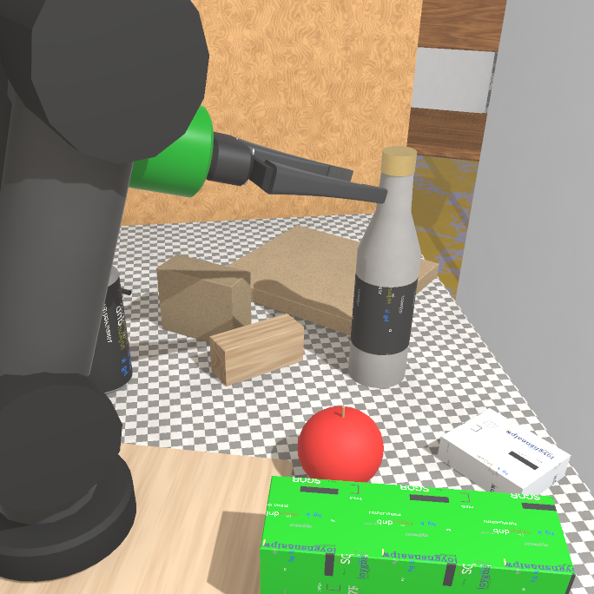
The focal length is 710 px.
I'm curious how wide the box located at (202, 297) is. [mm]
~105 mm
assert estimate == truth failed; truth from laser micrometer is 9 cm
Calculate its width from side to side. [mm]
90 mm
